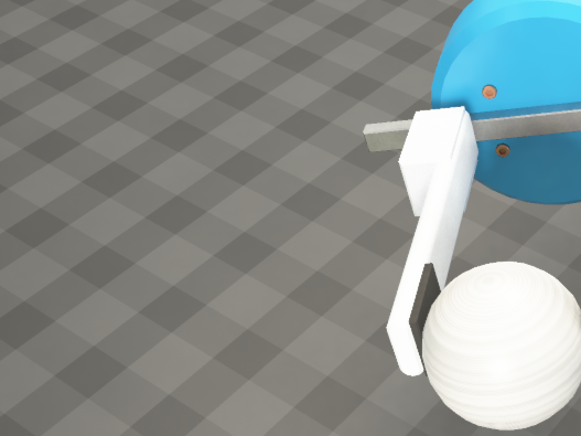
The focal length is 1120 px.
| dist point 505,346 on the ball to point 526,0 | 5.3 inches |
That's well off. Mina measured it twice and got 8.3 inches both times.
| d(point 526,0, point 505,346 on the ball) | 8.3 inches |
